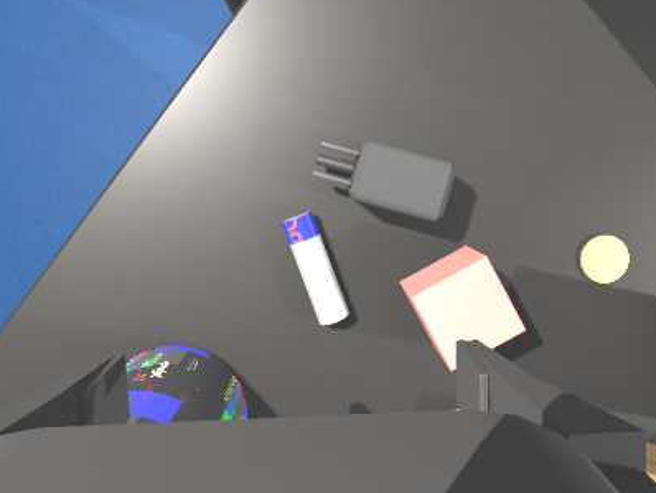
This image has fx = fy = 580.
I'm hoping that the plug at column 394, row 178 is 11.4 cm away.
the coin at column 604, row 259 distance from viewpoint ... 26.9 cm
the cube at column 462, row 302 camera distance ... 23.6 cm
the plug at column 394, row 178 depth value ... 23.2 cm
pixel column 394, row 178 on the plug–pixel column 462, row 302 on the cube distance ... 5.8 cm
